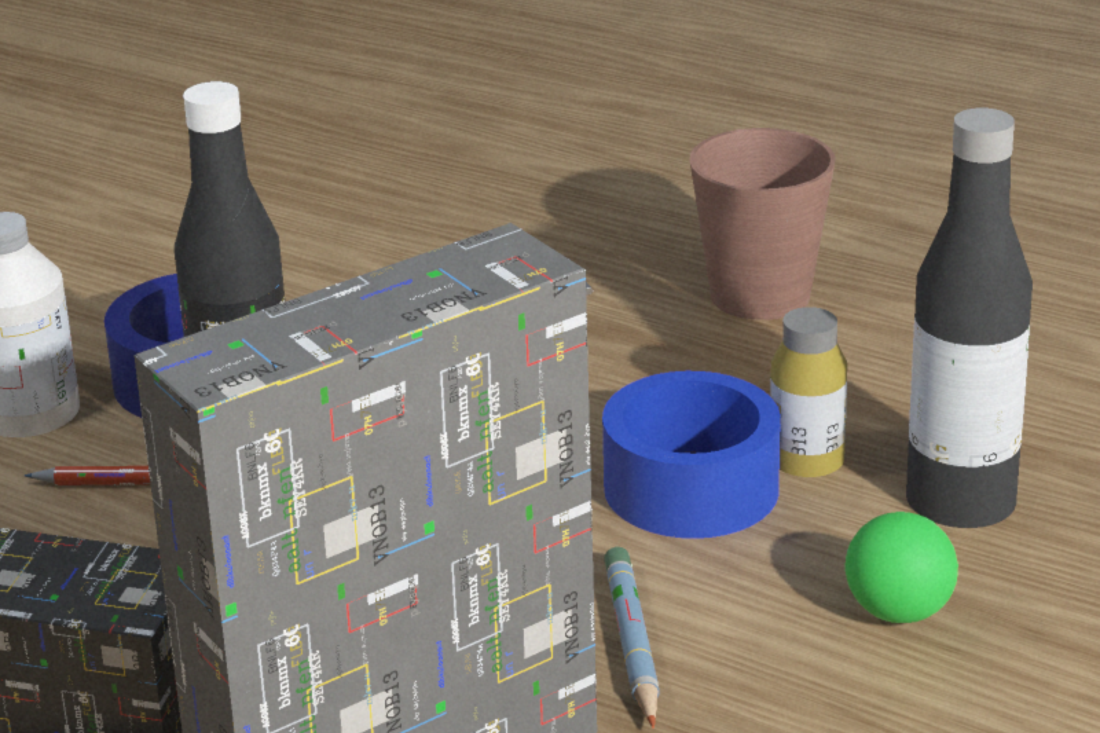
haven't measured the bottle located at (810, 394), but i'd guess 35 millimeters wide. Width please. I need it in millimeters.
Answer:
42 millimeters
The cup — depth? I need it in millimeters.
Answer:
1469 millimeters
